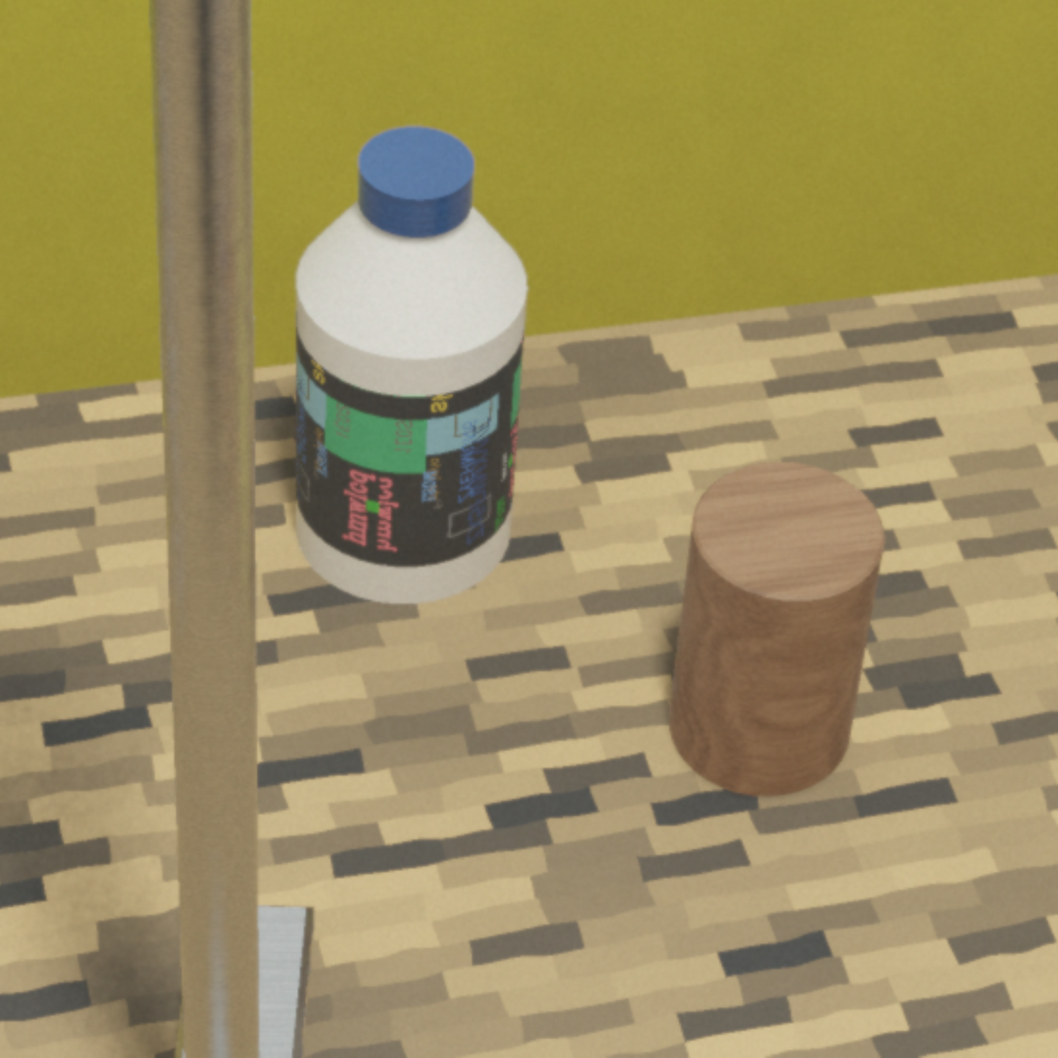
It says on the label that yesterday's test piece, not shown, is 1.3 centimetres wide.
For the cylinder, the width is 5 centimetres.
